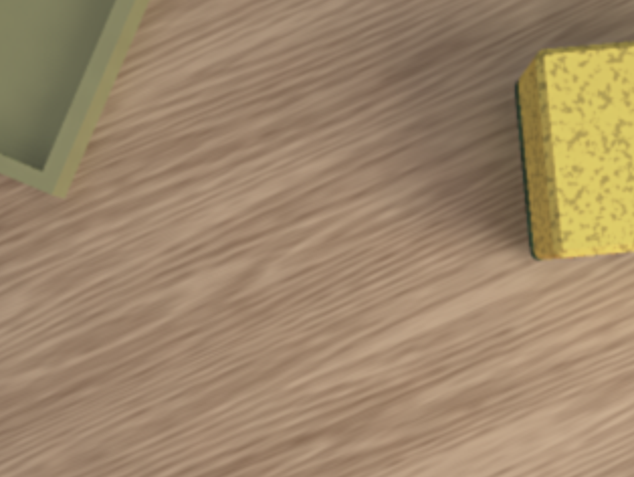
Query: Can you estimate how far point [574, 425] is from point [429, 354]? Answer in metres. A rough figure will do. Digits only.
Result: 0.05
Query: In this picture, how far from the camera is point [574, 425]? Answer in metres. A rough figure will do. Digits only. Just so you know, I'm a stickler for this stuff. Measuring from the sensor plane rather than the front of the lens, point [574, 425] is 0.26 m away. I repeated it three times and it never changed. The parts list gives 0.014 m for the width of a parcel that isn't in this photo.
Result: 0.26
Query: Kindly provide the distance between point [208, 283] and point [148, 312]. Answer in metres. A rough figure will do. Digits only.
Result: 0.02
